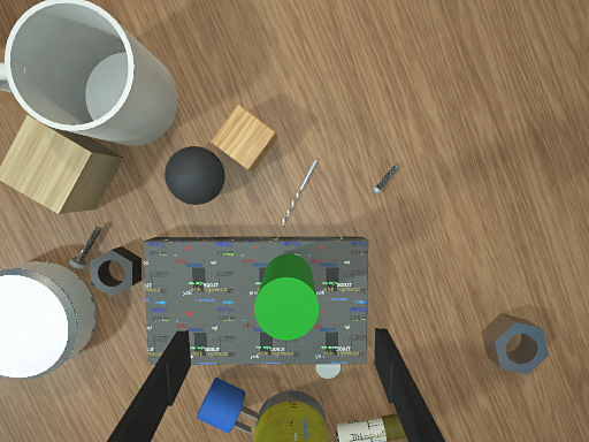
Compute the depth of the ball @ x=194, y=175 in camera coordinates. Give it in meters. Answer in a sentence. The ball @ x=194, y=175 sits about 0.249 m away.
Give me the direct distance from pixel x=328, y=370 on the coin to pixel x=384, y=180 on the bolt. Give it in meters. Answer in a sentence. The distance is about 0.163 m.
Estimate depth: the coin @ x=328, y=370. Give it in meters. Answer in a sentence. It's about 0.304 m away.
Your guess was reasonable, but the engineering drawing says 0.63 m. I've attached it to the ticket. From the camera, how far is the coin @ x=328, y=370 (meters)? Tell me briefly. 0.63 m from the camera.
